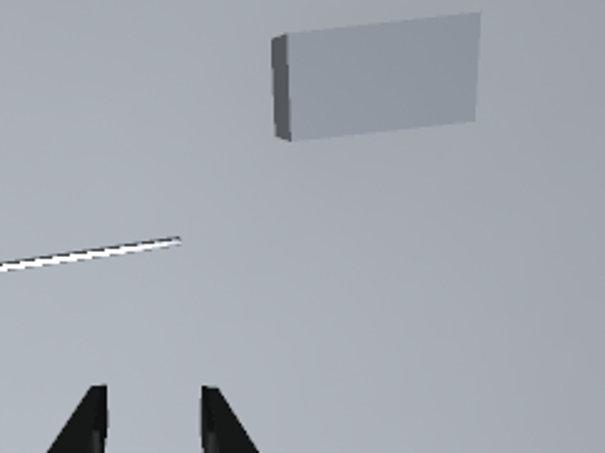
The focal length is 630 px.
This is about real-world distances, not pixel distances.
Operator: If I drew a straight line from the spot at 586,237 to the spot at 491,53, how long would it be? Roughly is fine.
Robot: approx. 7 cm
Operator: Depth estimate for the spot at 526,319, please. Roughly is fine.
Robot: approx. 25 cm
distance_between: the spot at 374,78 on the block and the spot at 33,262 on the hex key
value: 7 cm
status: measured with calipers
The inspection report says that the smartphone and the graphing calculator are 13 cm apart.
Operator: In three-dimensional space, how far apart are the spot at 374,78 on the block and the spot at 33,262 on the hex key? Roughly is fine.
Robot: 7 cm
